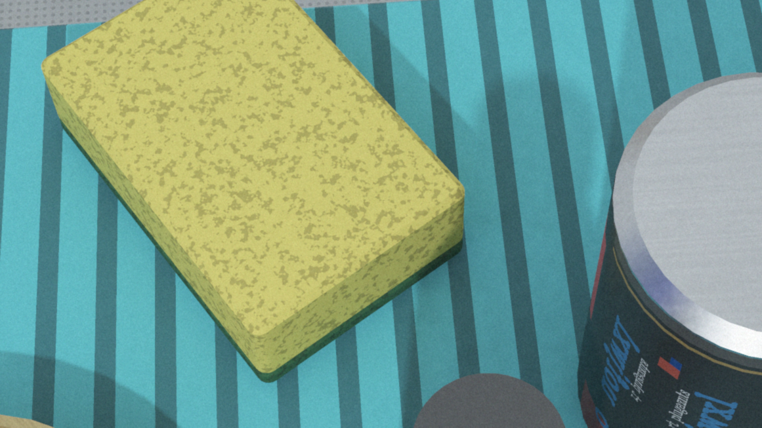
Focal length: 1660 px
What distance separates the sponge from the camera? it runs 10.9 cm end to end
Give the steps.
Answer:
Actual size = 10.9 cm (from the question)
Edges: (140, 1), (380, 307)
Size in the image = √((380 − 140)² + (307 − 1)²) = 389 px
Distance from the camera = focal length × actual size / size in the image = 1660 × 10.9 / 389 = 46.5 cm
